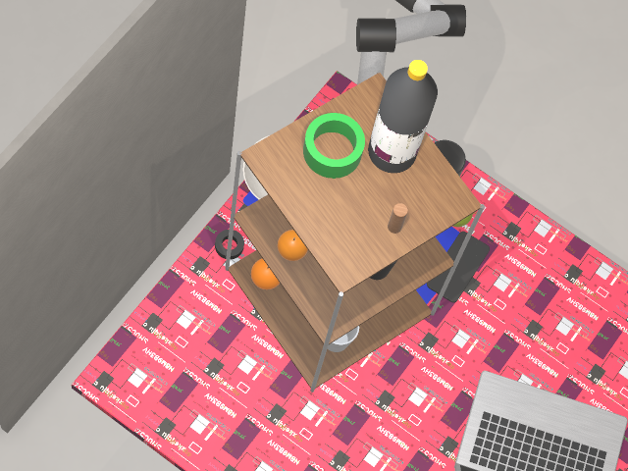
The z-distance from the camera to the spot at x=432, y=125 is 457 cm.
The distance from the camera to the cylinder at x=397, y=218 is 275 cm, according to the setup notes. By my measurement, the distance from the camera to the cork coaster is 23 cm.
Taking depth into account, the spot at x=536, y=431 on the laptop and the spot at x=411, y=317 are 35 cm apart.
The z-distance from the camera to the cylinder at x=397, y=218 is 275 cm.
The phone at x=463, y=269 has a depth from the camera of 340 cm.
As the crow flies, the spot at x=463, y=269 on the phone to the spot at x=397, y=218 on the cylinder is 68 cm.
